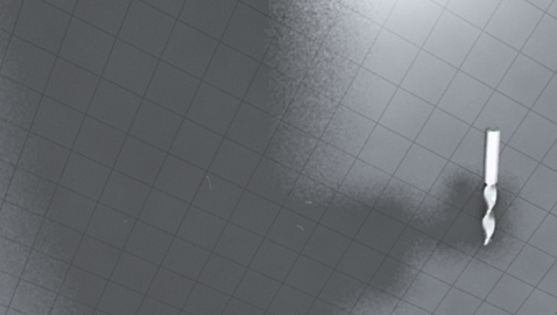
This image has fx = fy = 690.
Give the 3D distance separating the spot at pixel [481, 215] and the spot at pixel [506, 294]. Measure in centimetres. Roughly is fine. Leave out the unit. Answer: 6
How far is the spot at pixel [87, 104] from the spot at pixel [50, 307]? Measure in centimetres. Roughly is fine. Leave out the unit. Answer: 14
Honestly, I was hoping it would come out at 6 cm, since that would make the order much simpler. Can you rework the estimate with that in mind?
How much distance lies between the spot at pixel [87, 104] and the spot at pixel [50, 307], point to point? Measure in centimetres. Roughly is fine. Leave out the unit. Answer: 14
